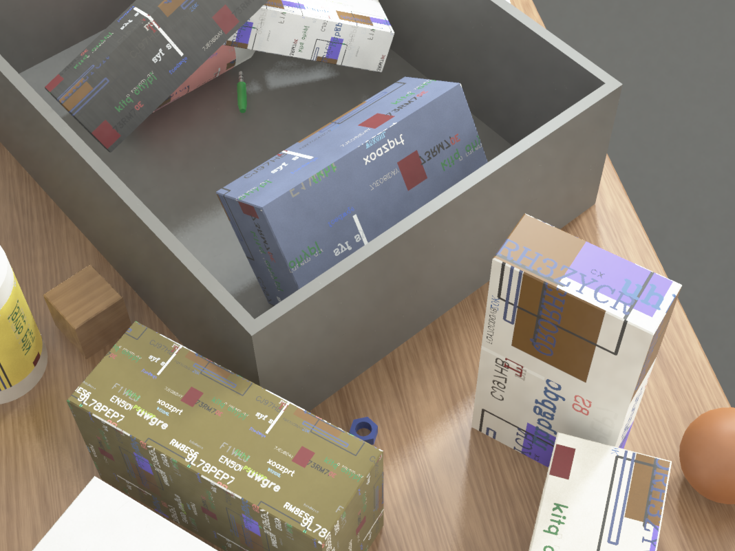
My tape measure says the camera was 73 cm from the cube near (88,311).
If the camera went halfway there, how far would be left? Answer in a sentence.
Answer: That comes to 36.5 cm.
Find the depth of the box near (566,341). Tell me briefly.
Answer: Depth: 59.4 cm.
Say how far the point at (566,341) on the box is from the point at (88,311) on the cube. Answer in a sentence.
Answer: I get 31.2 cm.
